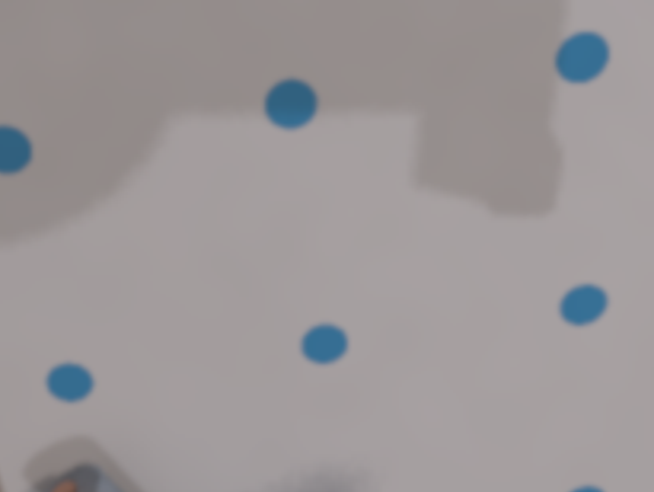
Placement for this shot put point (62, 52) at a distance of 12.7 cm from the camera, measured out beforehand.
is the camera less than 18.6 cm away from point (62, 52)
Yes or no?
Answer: yes
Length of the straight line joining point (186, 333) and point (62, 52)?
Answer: 3.7 cm
